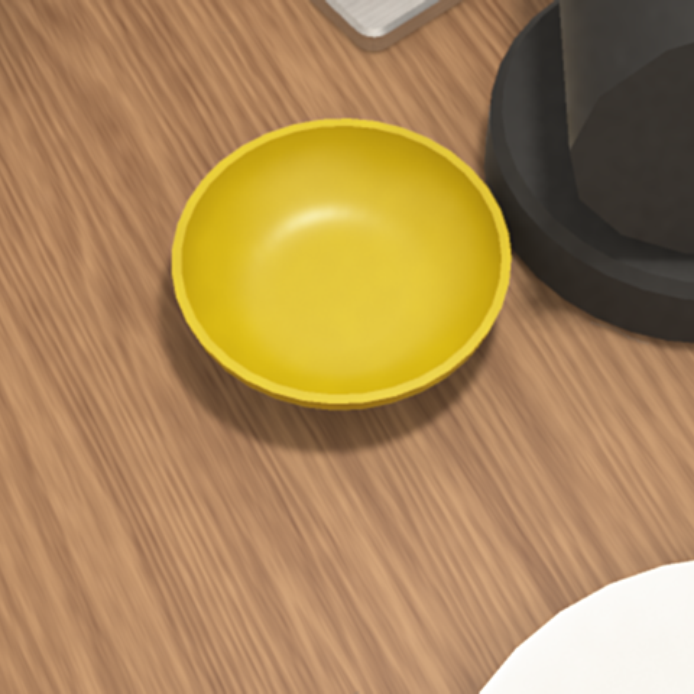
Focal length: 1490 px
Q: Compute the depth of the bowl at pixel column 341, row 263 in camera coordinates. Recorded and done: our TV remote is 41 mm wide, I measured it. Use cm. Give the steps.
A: Actual size ≈ 10.9 cm
Endpoints: (172, 264), (509, 264)
Apparent size = 509 - 172 = 337 px
Distance from the camera = focal length · actual size / apparent size = 1490 · 10.9 / 337 = 48.2 cm
